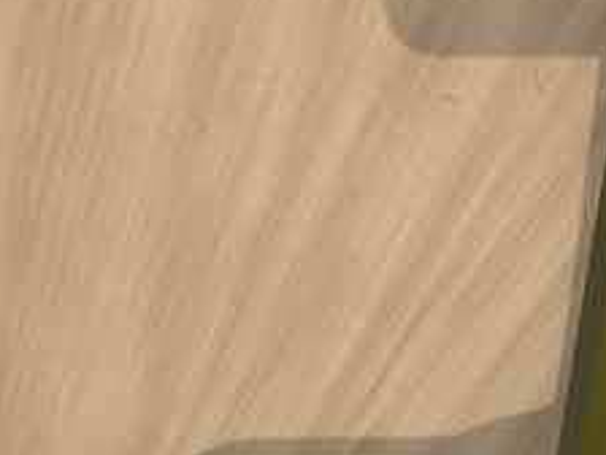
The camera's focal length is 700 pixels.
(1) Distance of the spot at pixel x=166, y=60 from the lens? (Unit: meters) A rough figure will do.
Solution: 0.1 m, roughly.
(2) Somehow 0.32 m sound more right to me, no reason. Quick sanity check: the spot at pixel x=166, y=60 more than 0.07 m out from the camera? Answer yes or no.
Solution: Yes.
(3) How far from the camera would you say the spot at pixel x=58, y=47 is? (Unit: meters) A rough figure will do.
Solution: Roughly 0.1 m.
